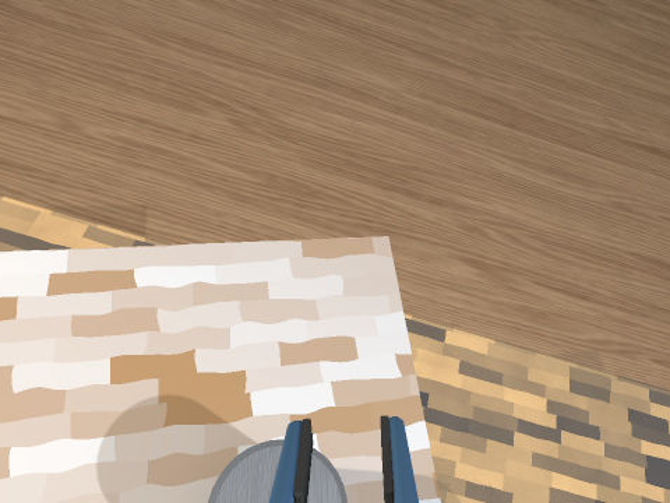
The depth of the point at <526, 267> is 1368 mm.
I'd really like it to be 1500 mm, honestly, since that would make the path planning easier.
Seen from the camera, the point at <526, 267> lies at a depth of 1368 mm.
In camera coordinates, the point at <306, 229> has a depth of 1315 mm.
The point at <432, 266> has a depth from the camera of 1325 mm.
